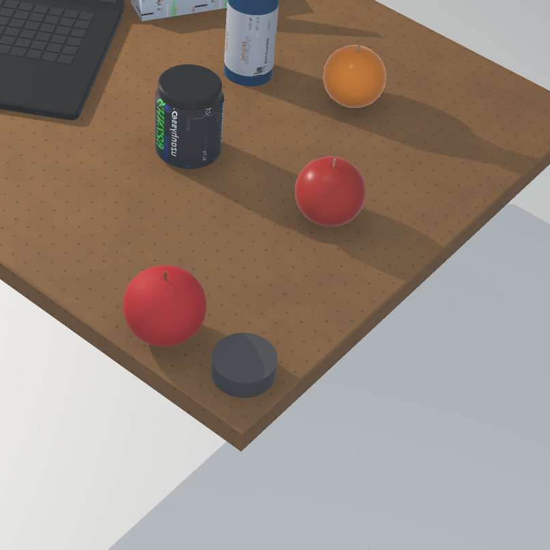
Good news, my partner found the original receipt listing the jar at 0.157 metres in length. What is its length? 0.157 metres
